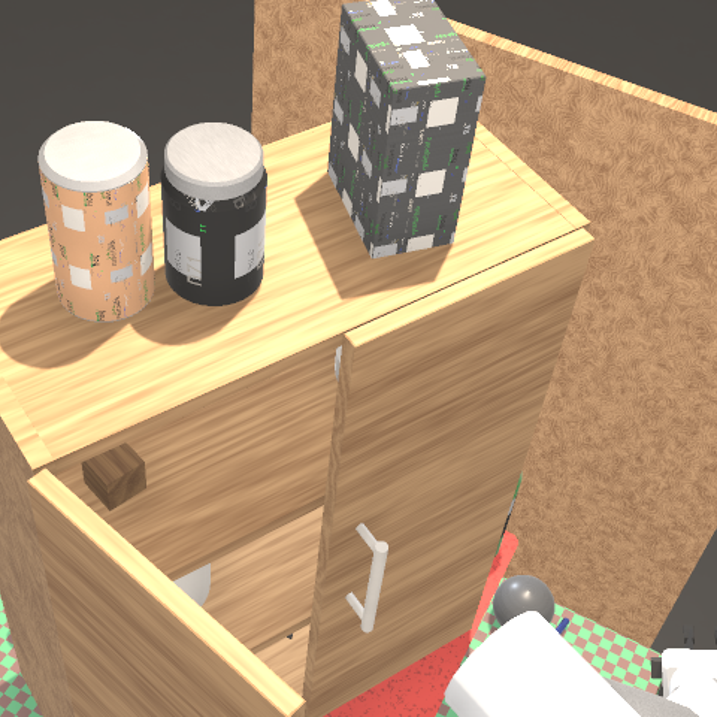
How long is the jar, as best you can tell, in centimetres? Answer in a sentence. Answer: The true length of the jar, not its pixel size, is 12.1 cm.
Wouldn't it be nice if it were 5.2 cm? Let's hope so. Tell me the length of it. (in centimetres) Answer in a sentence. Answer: The overall length of the jar works out to 12.1 cm.
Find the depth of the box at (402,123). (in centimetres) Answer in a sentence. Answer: Measured from the camera, the box at (402,123) is 77.8 cm away.
